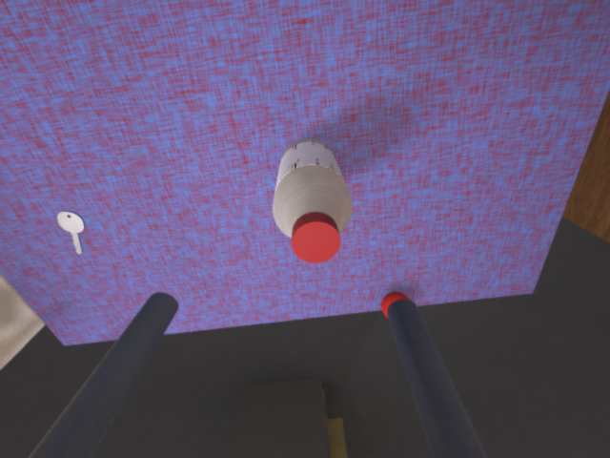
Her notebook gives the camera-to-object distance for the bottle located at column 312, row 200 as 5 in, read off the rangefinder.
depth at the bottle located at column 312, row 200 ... 5 in
